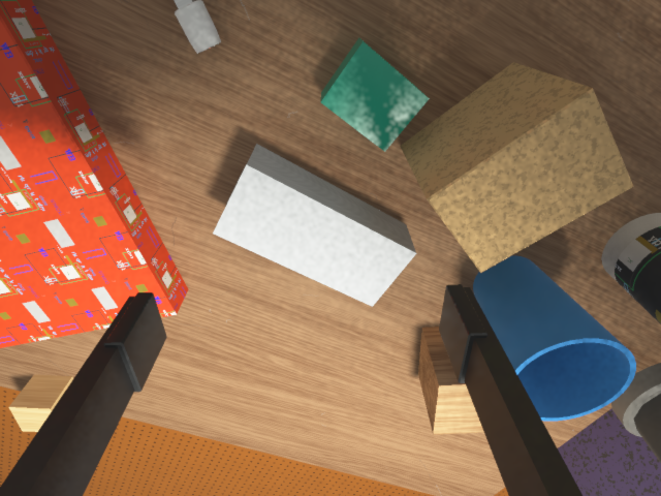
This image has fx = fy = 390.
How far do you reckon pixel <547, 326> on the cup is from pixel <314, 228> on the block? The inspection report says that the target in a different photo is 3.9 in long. It comes to 5.4 in.
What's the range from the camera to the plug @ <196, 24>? Around 7.6 in.
